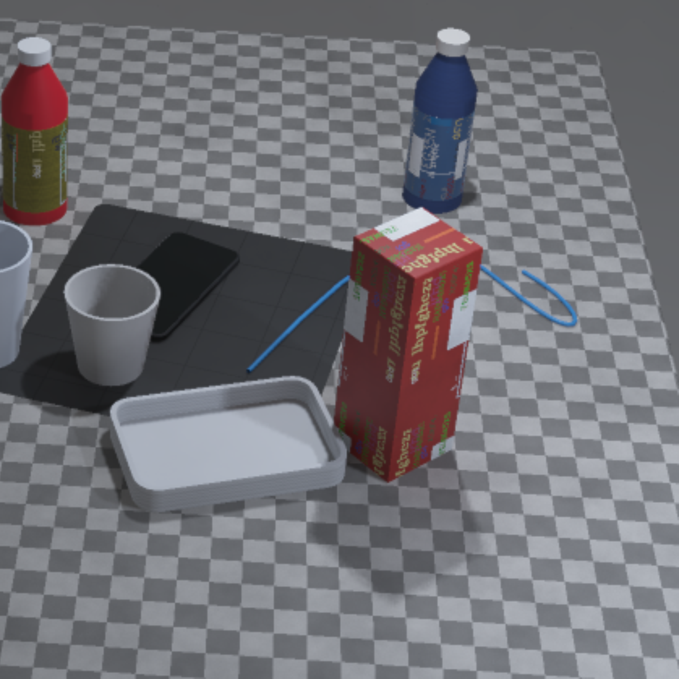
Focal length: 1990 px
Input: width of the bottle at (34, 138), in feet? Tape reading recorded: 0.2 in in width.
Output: About 0.2 feet, going by the photo. Is 0.2 in a typo?
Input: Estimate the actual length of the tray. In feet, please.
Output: 0.6 feet
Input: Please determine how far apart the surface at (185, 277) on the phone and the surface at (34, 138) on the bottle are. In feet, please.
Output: 0.6 feet
